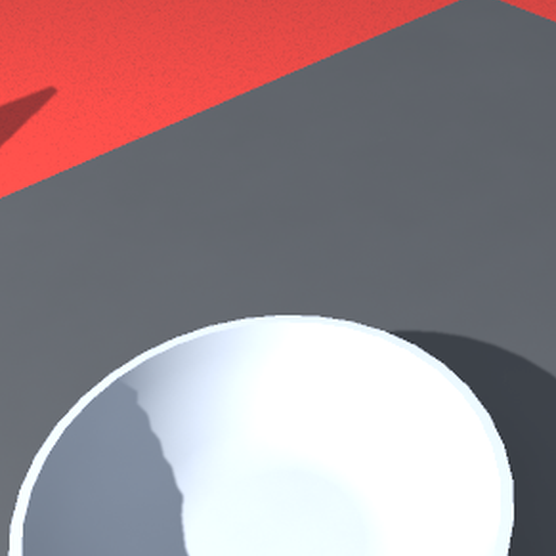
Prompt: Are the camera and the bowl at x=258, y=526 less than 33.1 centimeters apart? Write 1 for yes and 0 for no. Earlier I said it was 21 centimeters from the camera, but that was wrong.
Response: 1

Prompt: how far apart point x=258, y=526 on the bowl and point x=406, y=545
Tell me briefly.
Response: Just about 4.1 centimeters.

